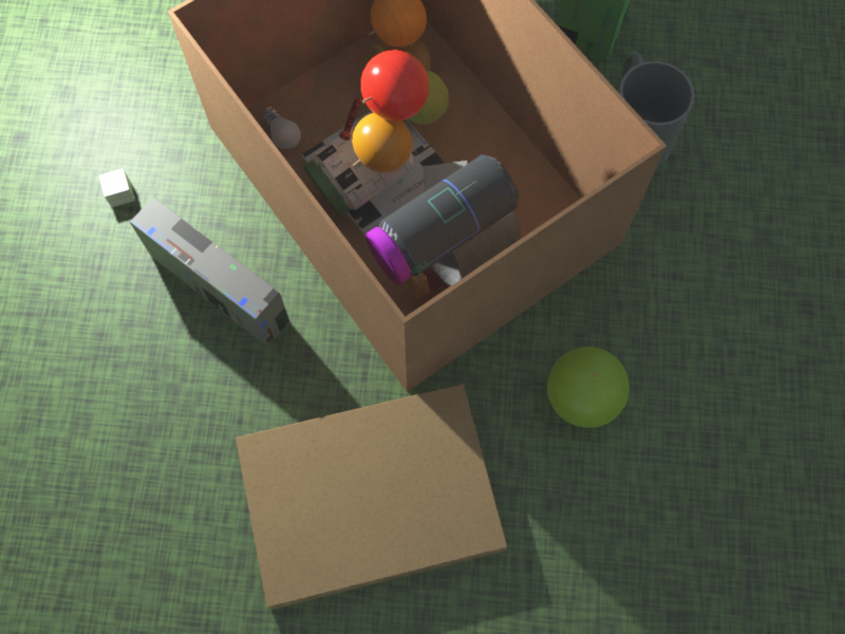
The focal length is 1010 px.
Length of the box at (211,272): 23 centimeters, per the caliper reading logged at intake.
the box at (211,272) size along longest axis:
23 centimeters
